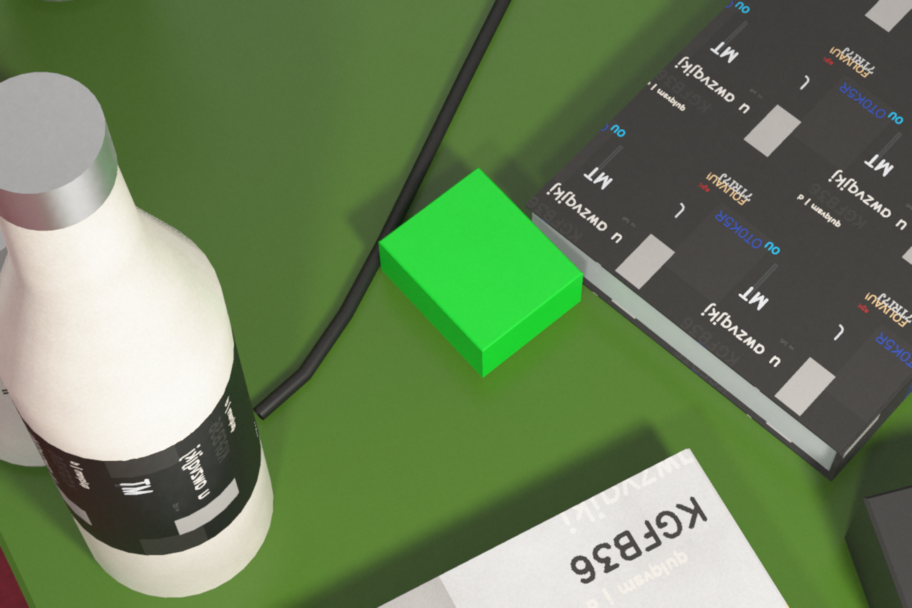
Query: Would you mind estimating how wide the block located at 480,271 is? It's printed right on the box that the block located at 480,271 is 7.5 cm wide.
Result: No need to estimate: it's 7.5 cm.
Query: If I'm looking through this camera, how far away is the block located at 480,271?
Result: 92 cm from the camera.
